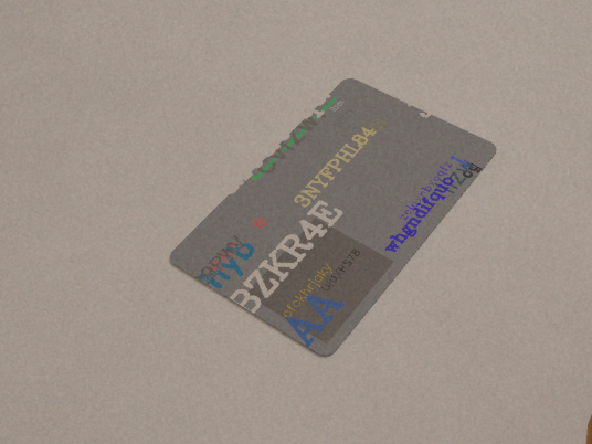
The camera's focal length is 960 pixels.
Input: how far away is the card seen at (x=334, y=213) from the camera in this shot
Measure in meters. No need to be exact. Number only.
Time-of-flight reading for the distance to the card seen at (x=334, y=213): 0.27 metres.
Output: 0.27
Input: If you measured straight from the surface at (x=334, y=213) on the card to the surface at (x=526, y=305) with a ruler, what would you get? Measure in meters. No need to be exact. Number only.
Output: 0.06
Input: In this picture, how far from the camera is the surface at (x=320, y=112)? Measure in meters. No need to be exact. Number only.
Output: 0.3
